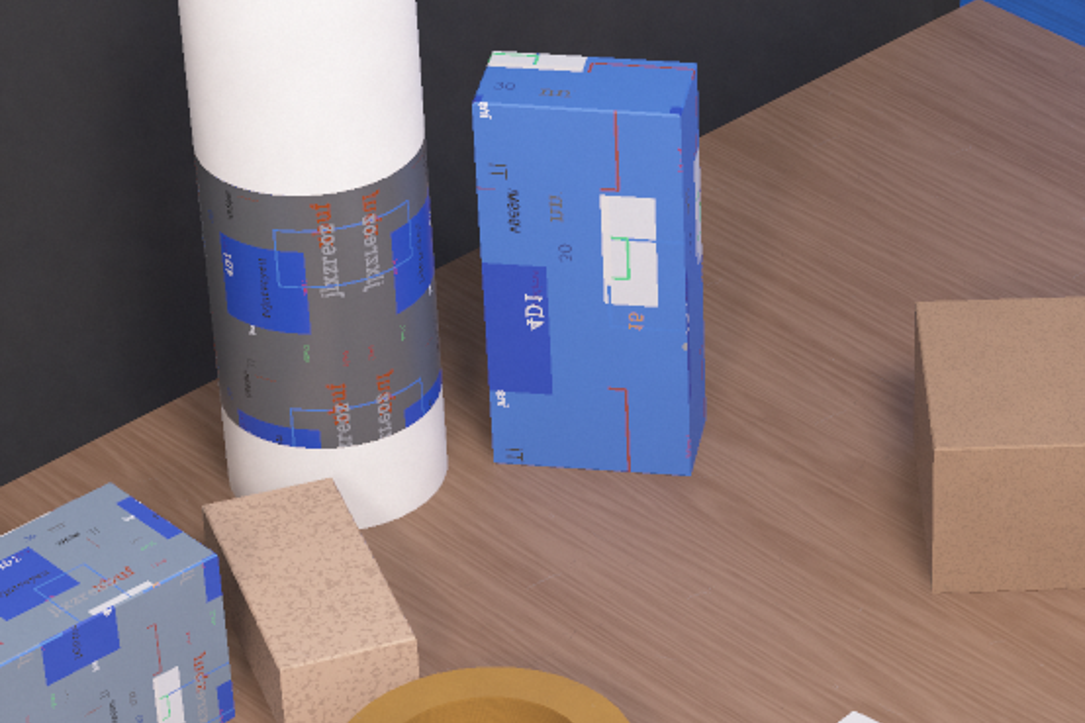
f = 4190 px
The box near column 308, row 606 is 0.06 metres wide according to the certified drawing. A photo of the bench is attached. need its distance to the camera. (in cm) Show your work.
Physical size = 6.0 cm (your figure)
Edges: (238, 634), (378, 569)
Apparent size = sqrt((378 - 238)^2 + (634 - 569)^2) = 154 px
Distance from the camera = focal length * physical size / apparent size = 4190 * 6.0 / 154 = 163.2 cm
